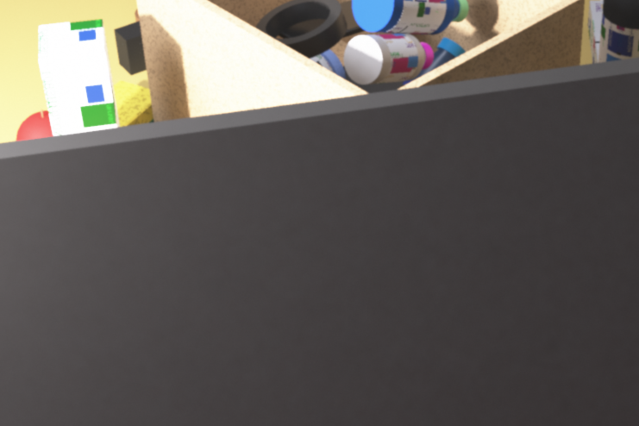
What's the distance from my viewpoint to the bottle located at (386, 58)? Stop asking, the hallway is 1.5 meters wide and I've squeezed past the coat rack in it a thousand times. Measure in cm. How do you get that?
True size ≈ 5.0 cm
Edges: (386, 34), (390, 81)
Size in the image = √((390 − 386)² + (81 − 34)²) = 47 px
Focal length ≈ 1360 px
Depth = focal length × true size ÷ size in the image = 1360 × 5.0 ÷ 47 = 144.7 cm
